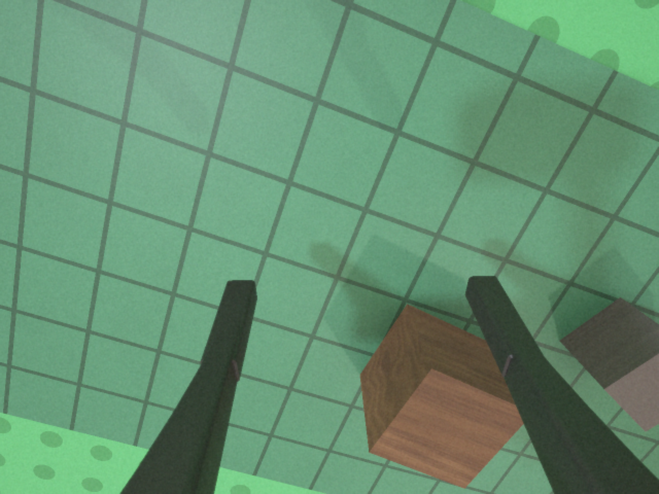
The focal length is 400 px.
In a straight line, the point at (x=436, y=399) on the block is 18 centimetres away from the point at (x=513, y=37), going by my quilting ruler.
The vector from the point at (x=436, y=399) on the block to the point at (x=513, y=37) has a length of 18 centimetres.
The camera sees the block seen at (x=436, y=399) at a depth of 19.5 centimetres.
